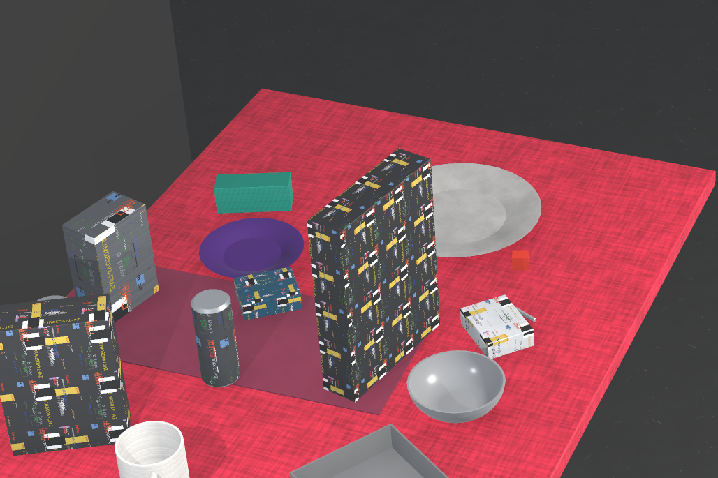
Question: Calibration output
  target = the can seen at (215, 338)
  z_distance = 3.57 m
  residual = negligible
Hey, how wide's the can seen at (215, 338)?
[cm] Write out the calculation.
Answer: Distance = 357.0 cm (as stated)
Edges: (196, 341), (234, 335)
Span in pixels = sqrt((234 - 196)^2 + (341 - 335)^2) = 38 px
Focal length: about 1920 px
Physical span = distance * span in pixels / focal length = 357.0 * 38 / 1920 = 7.1 cm
